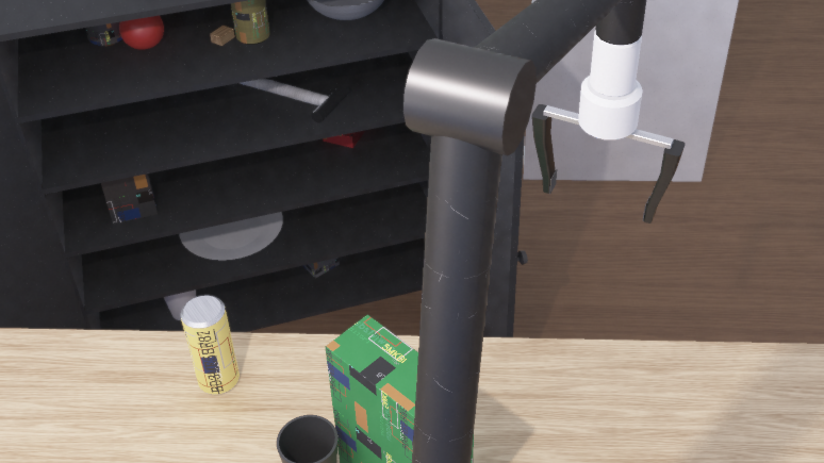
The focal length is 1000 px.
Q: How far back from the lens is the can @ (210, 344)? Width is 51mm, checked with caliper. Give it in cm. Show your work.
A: Real span = 5.1 cm (from the question)
Edges: (190, 350), (231, 339)
Span in the image = √((231 - 190)² + (350 - 339)²) = 42 px
Distance from the camera = focal length × real span / span in the image = 1000 × 5.1 / 42 = 121.4 cm
